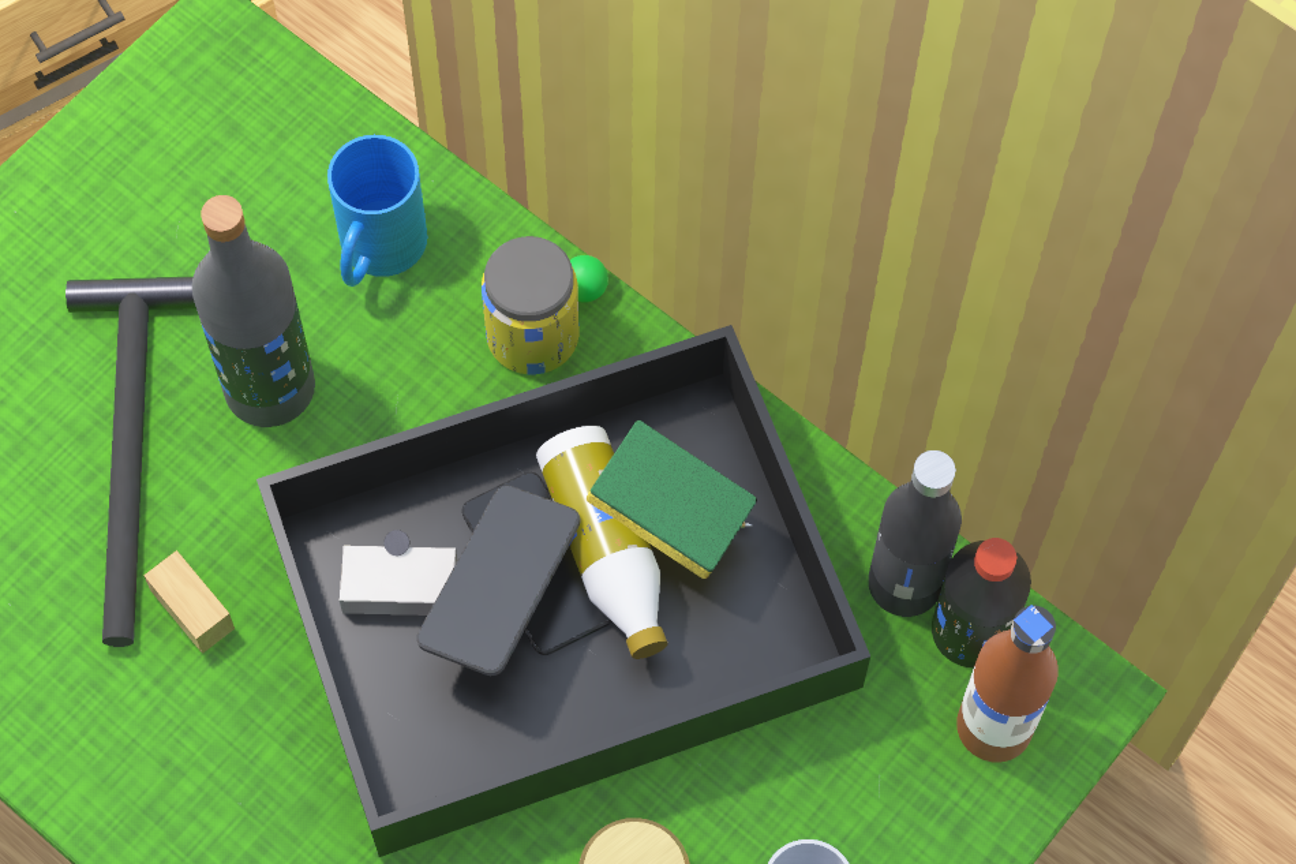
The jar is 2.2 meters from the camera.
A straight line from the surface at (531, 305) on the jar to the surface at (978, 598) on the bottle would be 0.43 meters long.
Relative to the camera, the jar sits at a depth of 2.2 meters.
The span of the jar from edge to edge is 0.08 meters.
